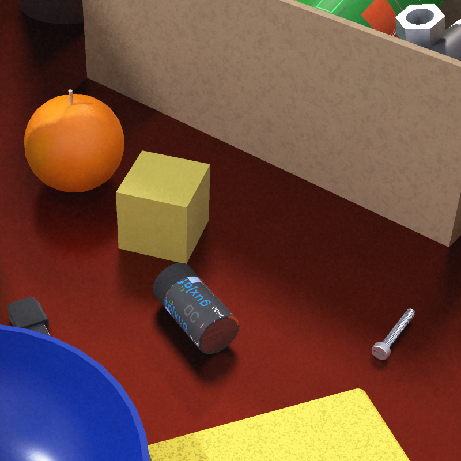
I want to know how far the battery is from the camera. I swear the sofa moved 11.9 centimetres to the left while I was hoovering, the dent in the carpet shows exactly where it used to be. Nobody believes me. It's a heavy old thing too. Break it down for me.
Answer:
Real size ≈ 5.5 cm
Endpoints: (164, 269), (227, 345)
Size in pixels = √((227 - 164)² + (345 - 269)²) = 99 px
Focal length ≈ 1080 px
Distance from the camera = focal length × real size / size in pixels = 1080 × 5.5 / 99 = 60.0 cm
